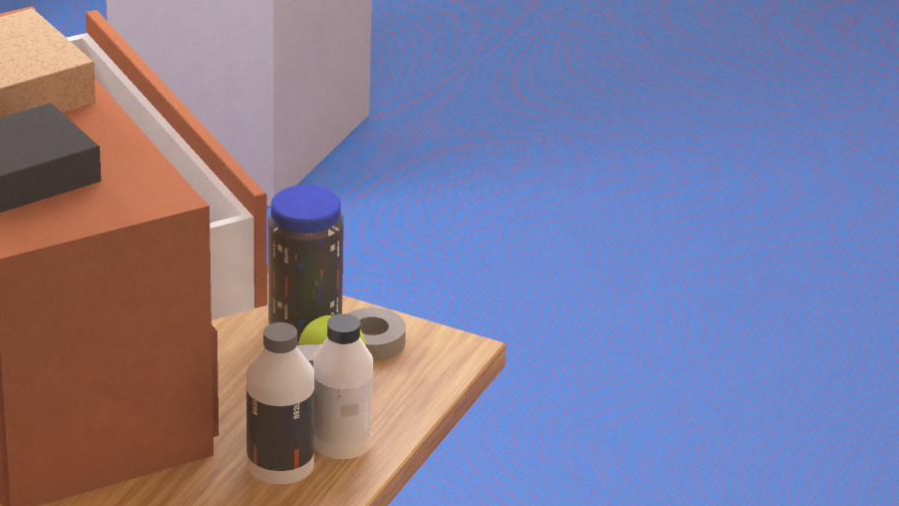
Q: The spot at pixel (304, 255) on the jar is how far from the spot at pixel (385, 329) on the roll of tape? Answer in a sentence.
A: I'd say 0.12 m.
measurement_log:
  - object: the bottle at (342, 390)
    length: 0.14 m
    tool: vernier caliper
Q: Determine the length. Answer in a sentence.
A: It's 0.14 m long.
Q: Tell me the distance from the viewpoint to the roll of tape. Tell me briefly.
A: 2.87 m from the camera.
